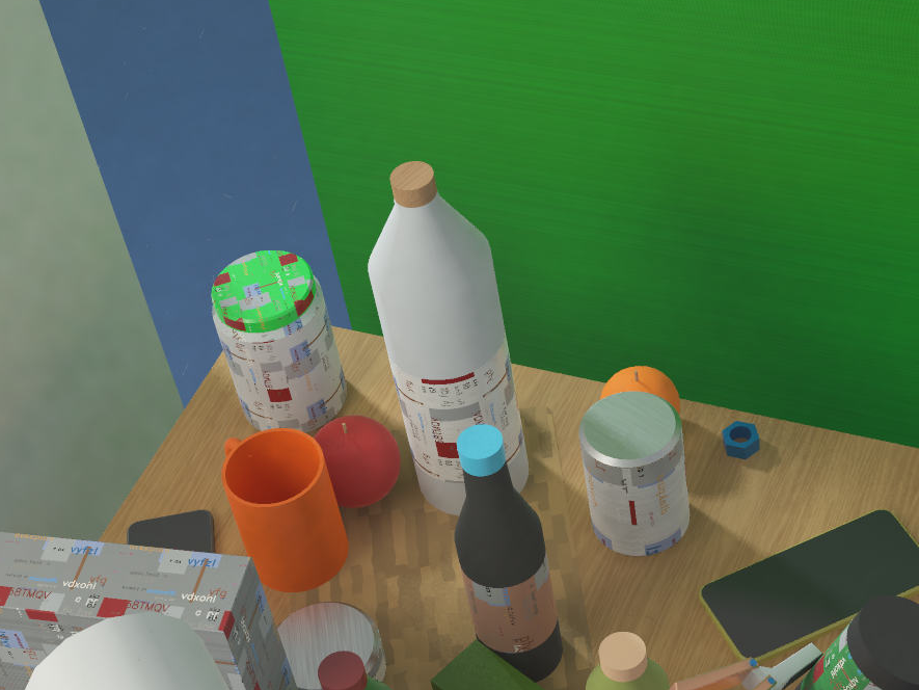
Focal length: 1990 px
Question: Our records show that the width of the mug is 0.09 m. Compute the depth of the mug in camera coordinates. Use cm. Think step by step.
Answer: True size: about 9.0 cm (from the question)
Opposite edges: (237, 523), (335, 495)
Size in pixels = sqrt((335 - 237)^2 + (523 - 495)^2) = 102 px
Distance from the camera = focal length * true size / size in pixels = 1990 * 9.0 / 102 = 175.6 cm
